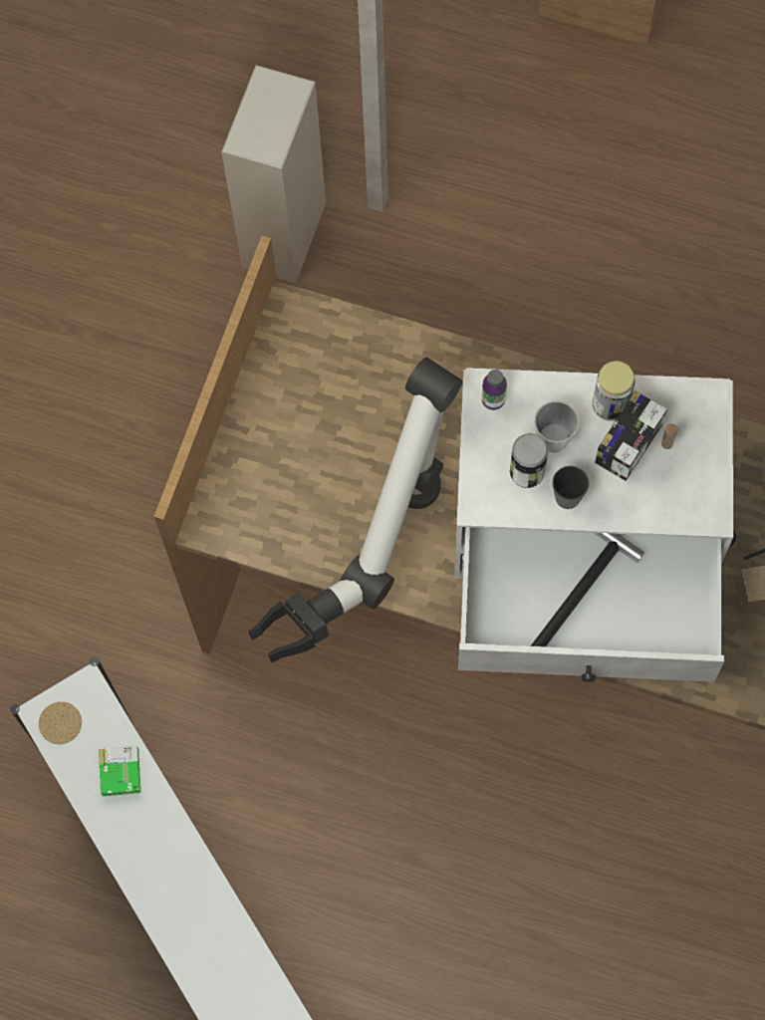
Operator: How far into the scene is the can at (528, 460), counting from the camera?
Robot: ~3.93 metres
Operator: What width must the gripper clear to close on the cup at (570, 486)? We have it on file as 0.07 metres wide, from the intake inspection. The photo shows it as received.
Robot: 0.07 metres
